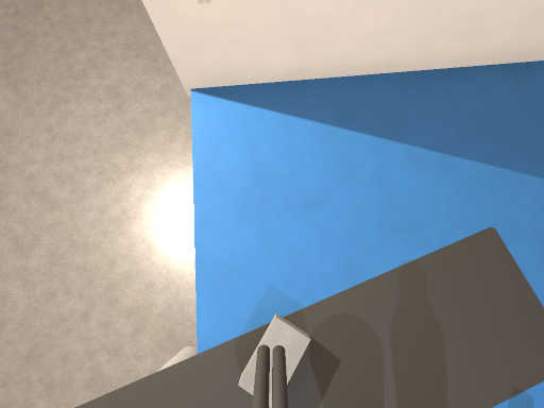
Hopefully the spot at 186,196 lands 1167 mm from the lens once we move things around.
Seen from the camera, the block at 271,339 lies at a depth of 331 mm.
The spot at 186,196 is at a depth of 1227 mm.
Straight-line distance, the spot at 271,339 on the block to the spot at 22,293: 1339 mm.
